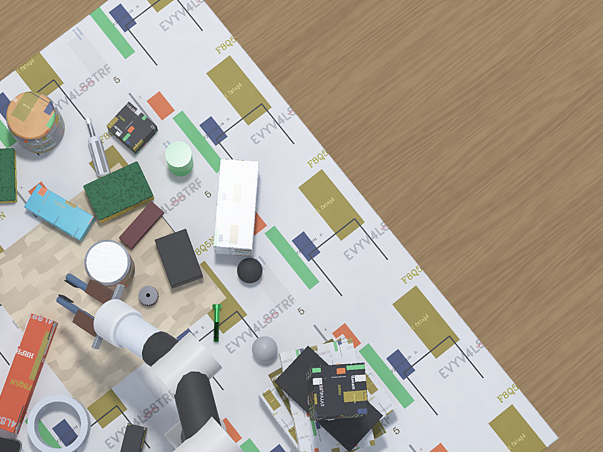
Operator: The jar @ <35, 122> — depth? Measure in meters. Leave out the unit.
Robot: 2.45
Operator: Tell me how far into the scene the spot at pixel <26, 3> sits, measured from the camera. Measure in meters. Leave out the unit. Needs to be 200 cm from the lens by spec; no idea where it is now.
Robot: 3.53
